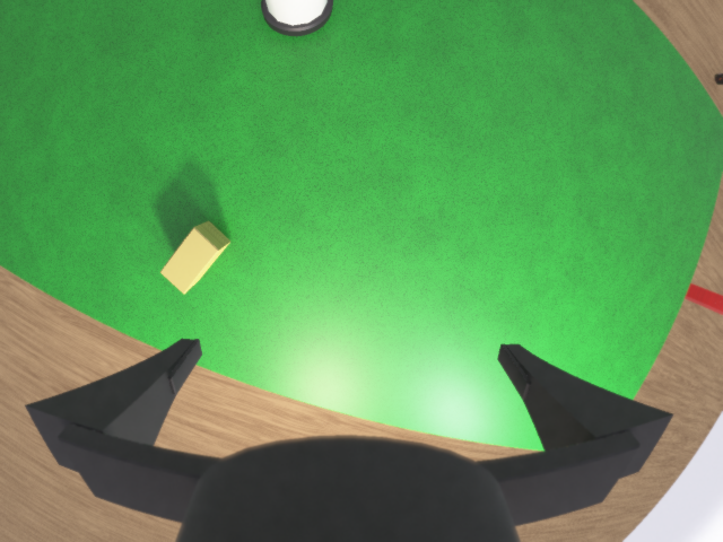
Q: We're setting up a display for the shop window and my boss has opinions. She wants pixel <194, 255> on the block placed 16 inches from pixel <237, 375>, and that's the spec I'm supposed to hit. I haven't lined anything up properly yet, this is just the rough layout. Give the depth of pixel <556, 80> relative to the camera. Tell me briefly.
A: Maybe 17 inches.
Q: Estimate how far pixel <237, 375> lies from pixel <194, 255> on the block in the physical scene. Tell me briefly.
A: 8 inches or so.
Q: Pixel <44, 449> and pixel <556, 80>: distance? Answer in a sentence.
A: I get 100 inches.
